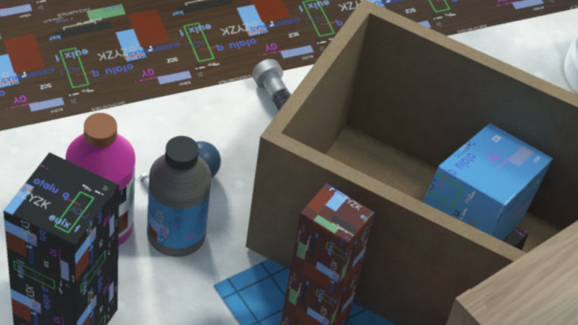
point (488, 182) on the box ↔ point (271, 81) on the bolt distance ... 30.1 centimeters.
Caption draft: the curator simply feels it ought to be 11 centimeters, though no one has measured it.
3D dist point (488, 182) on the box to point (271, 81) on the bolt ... 30.1 centimeters.
